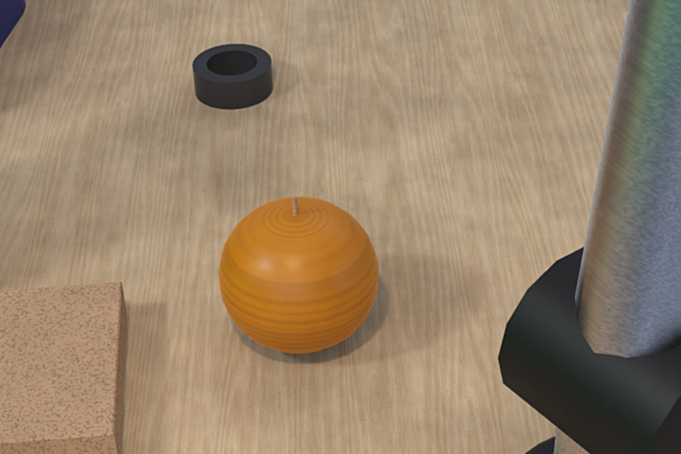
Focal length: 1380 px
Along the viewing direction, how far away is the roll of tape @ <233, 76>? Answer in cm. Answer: 85.1 cm
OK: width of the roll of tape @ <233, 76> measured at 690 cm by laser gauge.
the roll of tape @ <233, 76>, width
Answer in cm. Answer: That 690 cm doesn't fit this picture. I'd estimate 4.9 cm.
